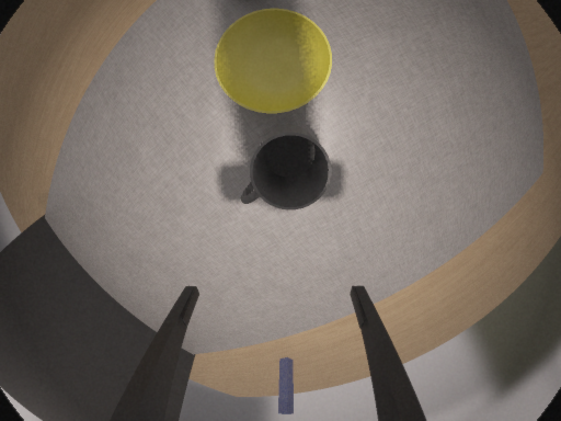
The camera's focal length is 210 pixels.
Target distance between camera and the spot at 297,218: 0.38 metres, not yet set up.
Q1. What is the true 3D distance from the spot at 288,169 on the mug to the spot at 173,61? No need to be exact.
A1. around 0.25 metres

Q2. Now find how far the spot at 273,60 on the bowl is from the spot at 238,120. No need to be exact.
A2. around 0.1 metres

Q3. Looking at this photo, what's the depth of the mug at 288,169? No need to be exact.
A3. around 0.3 metres

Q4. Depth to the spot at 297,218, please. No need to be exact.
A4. around 0.34 metres

